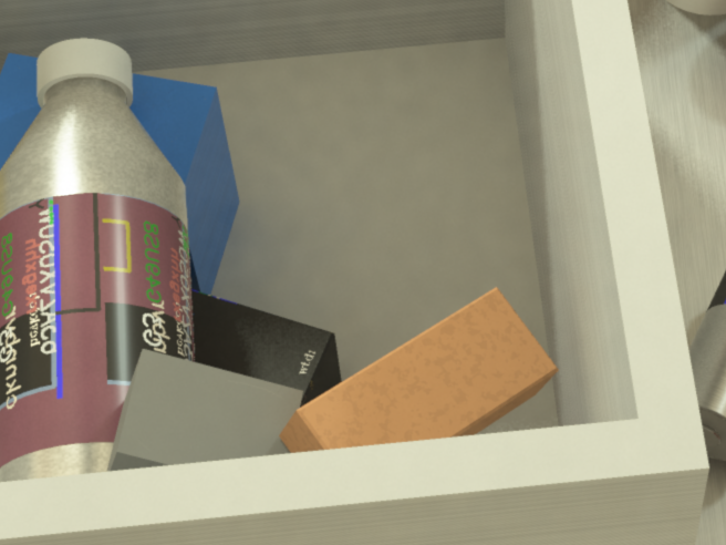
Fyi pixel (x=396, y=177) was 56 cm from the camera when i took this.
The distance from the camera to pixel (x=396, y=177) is 56 cm.
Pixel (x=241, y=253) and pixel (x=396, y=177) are 5 cm apart.
